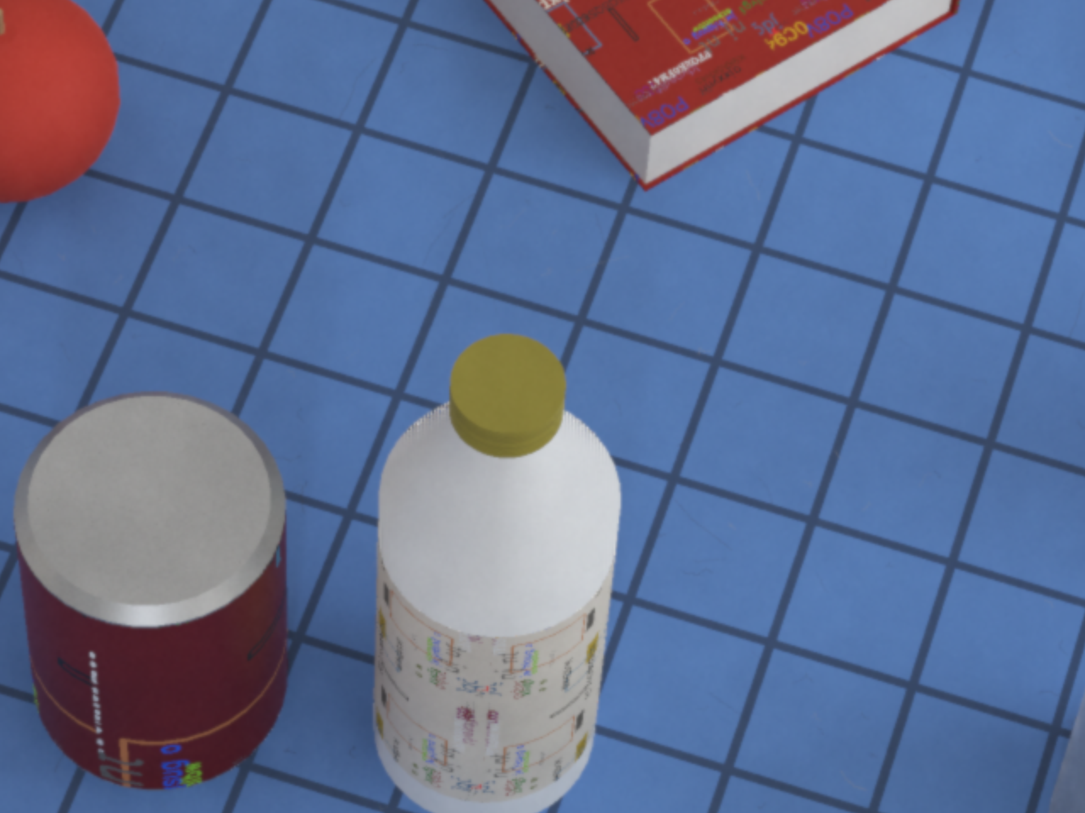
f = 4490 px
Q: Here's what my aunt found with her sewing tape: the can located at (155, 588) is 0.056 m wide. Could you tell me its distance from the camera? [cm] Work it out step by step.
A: Physical size: about 5.6 cm, as given
Edges: (22, 592), (284, 589)
Size in pixels = sqrt((284 - 22)^2 + (592 - 589)^2) = 262 px
Distance from the camera = focal length * physical size / size in pixels = 4490 * 5.6 / 262 = 96.0 cm
